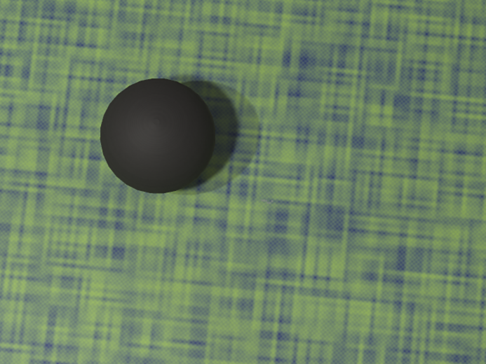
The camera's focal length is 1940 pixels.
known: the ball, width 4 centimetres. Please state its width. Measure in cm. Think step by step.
True size = 4.0 cm (your figure)
No estimate is needed, so the answer is 4.0 cm.
